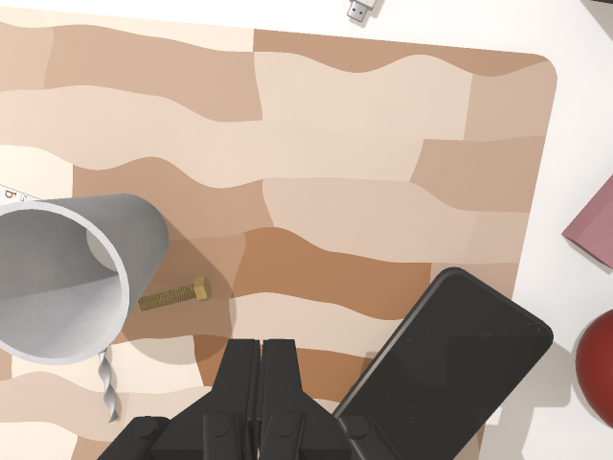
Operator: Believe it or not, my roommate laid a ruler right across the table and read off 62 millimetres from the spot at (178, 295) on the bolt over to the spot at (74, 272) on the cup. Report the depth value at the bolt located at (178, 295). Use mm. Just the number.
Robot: 290
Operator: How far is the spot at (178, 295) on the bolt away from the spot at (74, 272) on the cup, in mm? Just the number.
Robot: 62
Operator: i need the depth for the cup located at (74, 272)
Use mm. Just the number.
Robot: 271
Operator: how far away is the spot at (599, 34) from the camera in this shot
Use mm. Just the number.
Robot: 259
